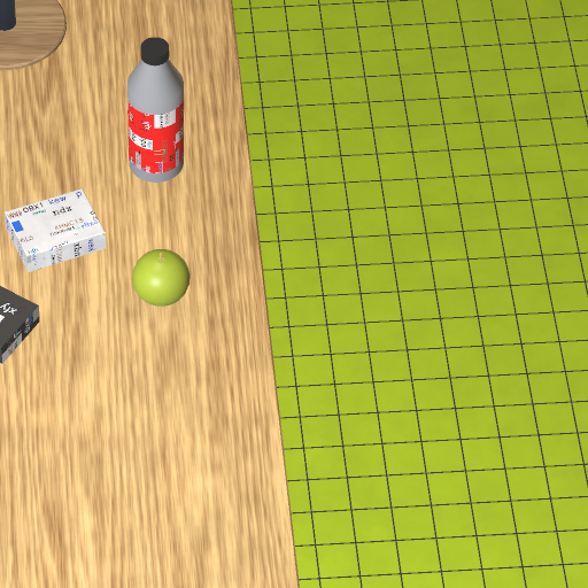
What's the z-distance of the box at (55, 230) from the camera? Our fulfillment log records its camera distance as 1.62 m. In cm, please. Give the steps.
Distance ≈ 162.0 cm (as stated)
No estimate is needed, so the answer is 162.0 cm.
